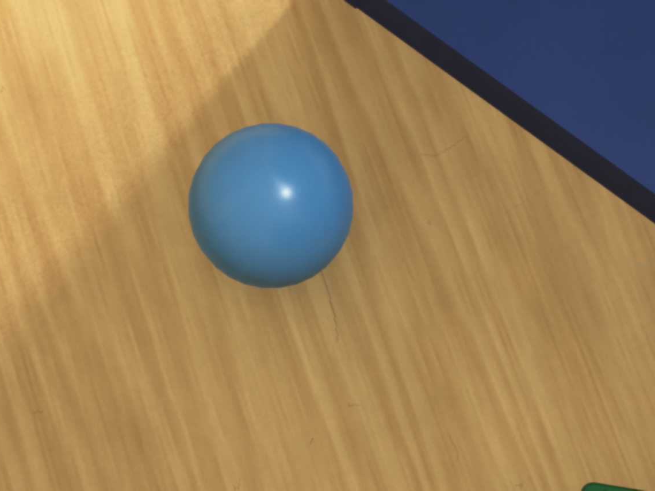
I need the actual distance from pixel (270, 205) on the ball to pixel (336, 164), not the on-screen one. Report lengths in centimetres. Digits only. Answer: 2.3
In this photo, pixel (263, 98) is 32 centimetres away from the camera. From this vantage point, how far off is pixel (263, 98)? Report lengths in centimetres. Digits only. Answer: 32
